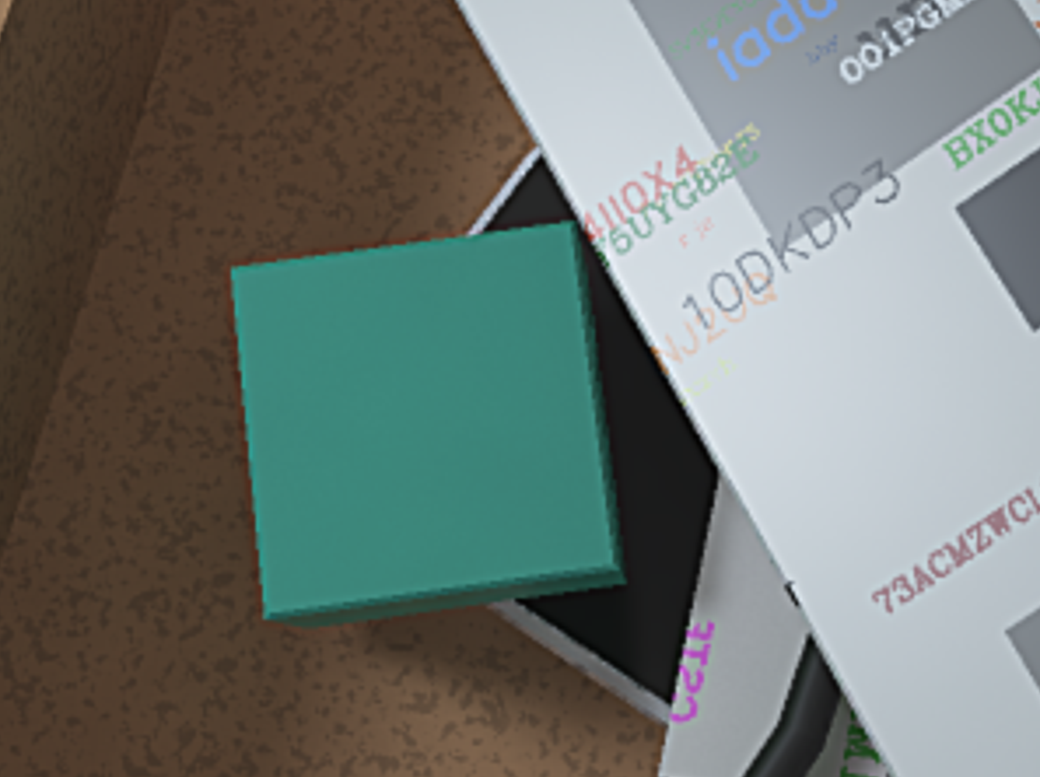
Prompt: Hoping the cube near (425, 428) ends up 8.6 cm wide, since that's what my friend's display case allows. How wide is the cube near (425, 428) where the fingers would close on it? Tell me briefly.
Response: Probably around 4.7 cm.

